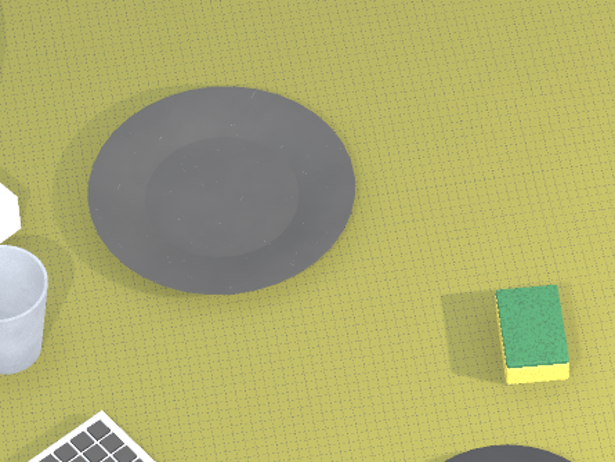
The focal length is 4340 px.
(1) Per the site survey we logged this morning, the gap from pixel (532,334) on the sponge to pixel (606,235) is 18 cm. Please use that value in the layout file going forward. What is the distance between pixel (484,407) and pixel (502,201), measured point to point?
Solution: 27 cm.
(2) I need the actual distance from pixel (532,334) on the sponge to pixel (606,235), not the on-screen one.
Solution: 18 cm.
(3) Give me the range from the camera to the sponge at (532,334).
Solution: 450 cm.
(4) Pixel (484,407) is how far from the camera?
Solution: 449 cm.
